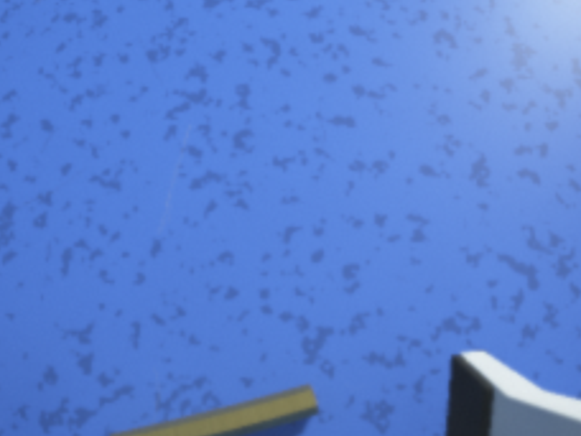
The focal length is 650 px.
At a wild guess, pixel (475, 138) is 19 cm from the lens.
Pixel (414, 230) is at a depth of 15 cm.
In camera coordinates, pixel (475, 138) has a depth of 16 cm.
